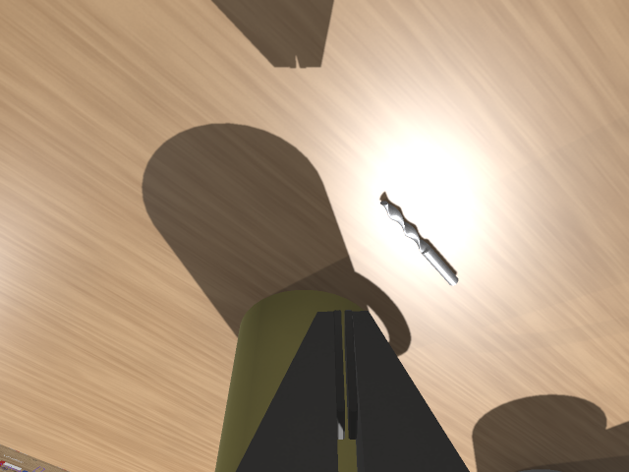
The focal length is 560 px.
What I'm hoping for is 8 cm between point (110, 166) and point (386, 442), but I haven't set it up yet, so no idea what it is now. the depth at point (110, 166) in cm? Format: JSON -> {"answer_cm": 20.8}
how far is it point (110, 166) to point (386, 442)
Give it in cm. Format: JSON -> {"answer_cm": 14.6}
